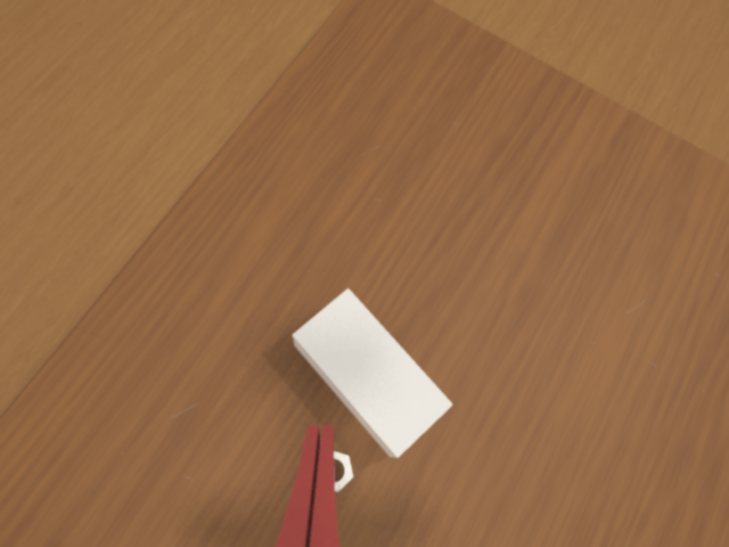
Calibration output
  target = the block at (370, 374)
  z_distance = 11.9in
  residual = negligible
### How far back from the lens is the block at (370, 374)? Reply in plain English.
Relative to the camera, the block at (370, 374) sits at a depth of 11.9in.

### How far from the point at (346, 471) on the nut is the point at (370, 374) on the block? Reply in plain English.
The 3D distance between the point at (370, 374) on the block and the point at (346, 471) on the nut comes to 2.2in.

